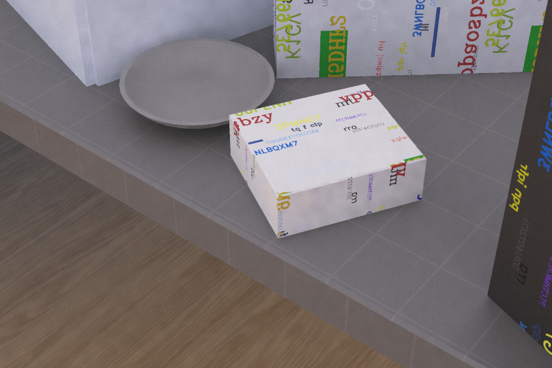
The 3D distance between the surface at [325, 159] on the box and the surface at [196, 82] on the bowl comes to 131 mm.
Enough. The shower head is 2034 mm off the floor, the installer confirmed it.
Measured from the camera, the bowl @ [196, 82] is 580 mm away.
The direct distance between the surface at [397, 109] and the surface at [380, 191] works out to 94 mm.
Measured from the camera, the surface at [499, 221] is 490 mm away.
